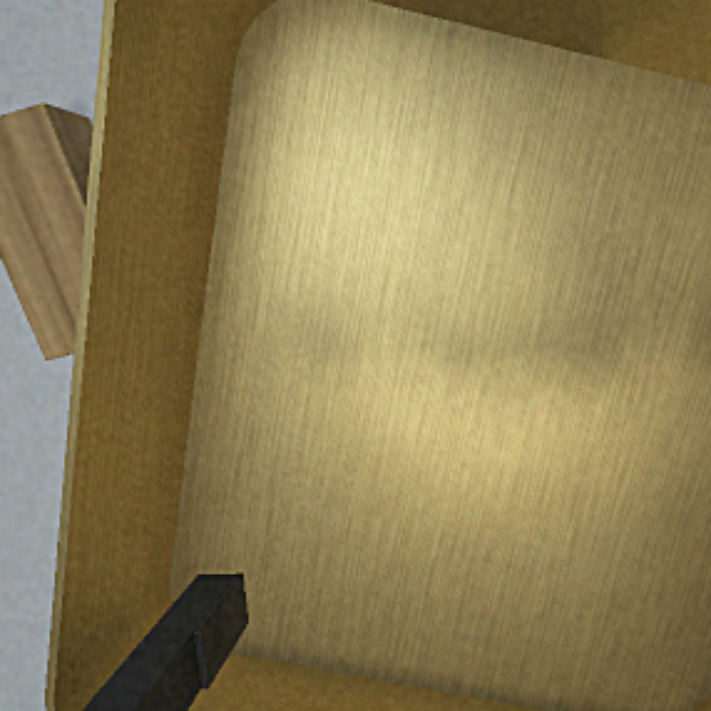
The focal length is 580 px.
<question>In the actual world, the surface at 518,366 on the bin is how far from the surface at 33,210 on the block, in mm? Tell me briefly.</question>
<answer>approx 153 millimetres</answer>
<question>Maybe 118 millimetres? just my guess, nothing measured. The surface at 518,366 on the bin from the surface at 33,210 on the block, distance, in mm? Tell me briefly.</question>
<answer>153 millimetres</answer>
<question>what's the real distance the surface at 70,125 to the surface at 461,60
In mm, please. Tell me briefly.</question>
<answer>119 millimetres</answer>
